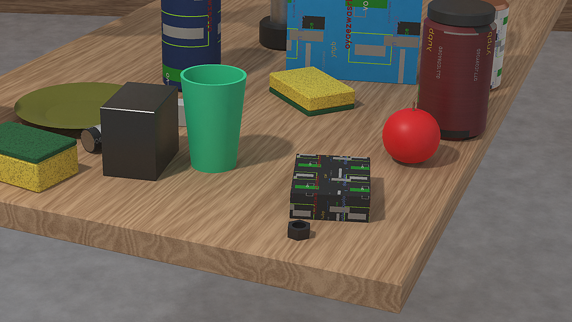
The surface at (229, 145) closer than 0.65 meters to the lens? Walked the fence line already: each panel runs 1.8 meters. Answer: no
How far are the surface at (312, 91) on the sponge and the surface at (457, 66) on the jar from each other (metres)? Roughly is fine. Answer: 0.19
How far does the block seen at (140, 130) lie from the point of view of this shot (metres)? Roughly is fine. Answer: 0.99
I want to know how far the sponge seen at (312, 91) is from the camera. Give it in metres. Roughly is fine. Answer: 1.2
